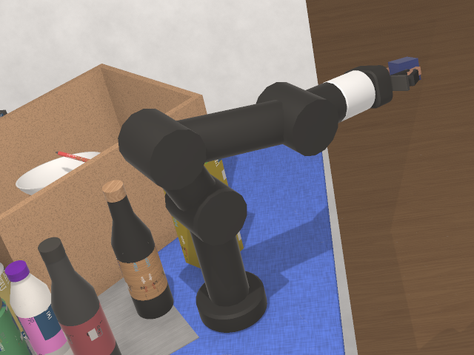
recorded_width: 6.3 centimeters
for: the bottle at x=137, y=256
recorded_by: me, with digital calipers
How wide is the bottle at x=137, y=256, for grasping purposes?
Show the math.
Actual span = 6.3 cm (your figure)
So the width is 6.3 cm.
